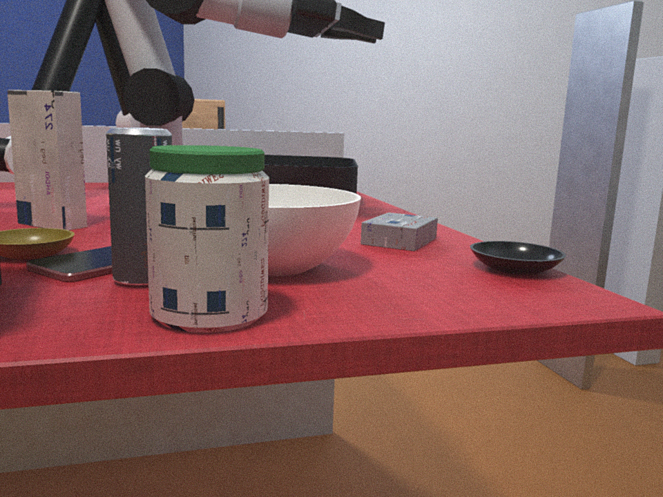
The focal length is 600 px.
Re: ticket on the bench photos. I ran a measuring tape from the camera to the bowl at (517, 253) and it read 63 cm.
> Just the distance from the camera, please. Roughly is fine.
63 cm
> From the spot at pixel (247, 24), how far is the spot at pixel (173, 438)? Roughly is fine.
99 cm
